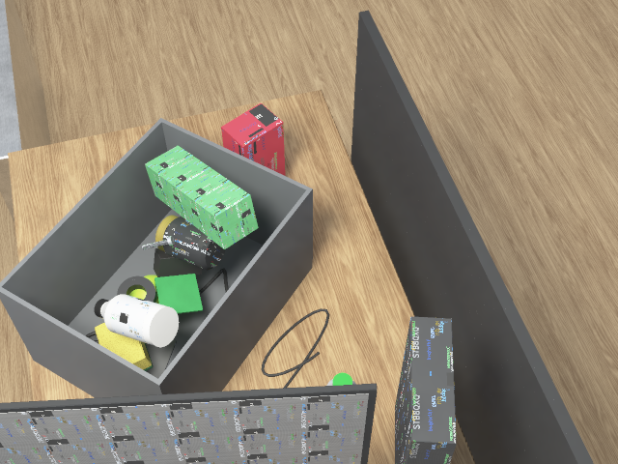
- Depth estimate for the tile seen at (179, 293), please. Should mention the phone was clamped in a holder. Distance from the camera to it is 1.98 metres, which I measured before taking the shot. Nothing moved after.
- The camera sees the tile seen at (179, 293) at a depth of 1.98 metres.
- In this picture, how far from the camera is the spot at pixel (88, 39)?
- Relative to the camera, the spot at pixel (88, 39) sits at a depth of 4.531 metres.
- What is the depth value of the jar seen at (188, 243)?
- The depth of the jar seen at (188, 243) is 1.9 metres.
